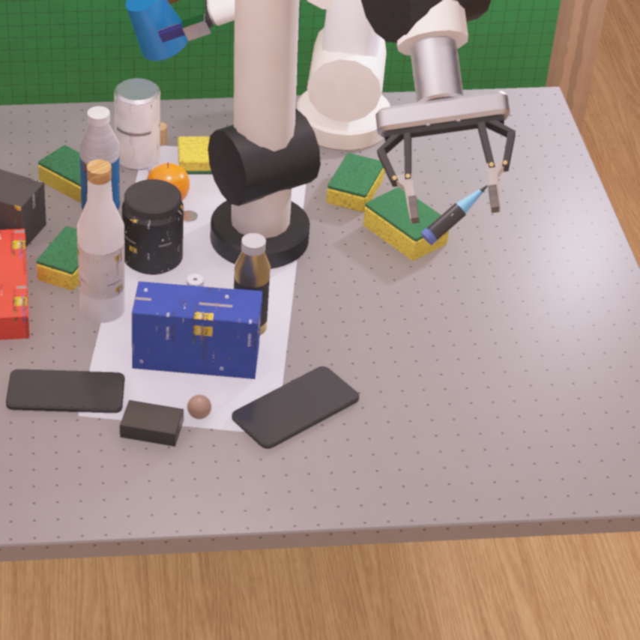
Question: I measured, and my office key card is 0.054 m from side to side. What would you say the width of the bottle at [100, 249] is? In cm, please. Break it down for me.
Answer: Depth: about 217.2 cm
Opposite edges: (77, 241), (124, 240)
Size in the image = sqrt((124 - 77)^2 + (241 - 240)^2) = 47 px
Focal length: about 1700 px
True size = depth * size in the image / focal length = 217.2 * 47 / 1700 = 6.0 cm
